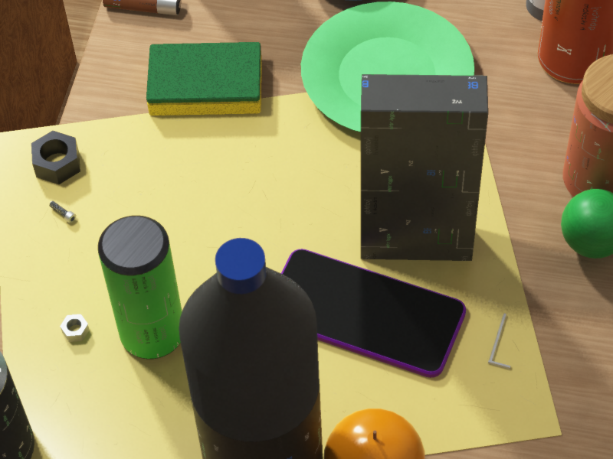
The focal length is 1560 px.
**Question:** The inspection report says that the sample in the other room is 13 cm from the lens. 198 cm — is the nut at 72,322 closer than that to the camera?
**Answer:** Yes.

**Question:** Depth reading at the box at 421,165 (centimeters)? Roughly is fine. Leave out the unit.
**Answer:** 119

